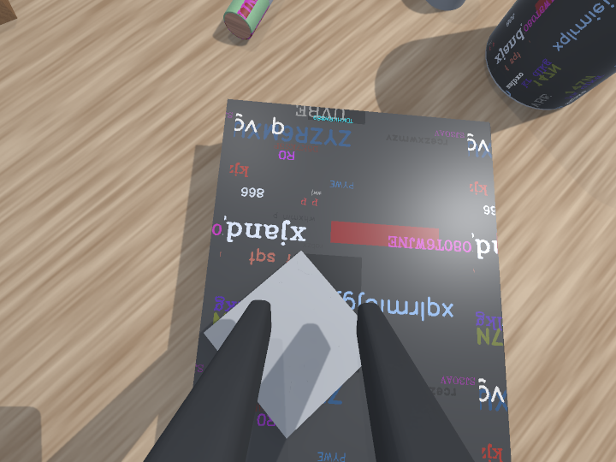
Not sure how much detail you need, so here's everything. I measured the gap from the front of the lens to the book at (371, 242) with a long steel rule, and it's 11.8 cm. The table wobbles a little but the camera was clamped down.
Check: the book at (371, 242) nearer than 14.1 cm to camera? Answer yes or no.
yes

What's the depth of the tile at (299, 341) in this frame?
10.8 cm

